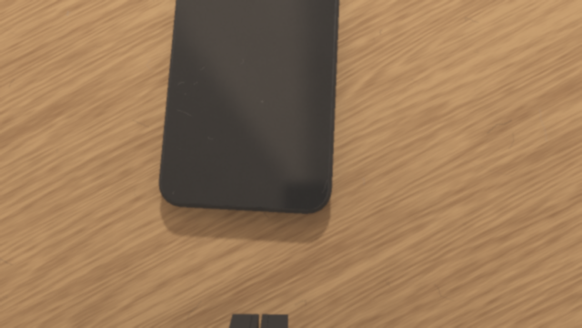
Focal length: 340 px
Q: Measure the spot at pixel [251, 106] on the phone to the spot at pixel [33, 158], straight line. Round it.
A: Close to 11 centimeters.
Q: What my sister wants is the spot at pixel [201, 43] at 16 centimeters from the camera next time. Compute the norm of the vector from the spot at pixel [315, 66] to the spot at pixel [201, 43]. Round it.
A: Straight line: 5 centimeters.
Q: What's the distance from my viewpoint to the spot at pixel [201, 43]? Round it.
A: Its depth is about 15 centimeters.
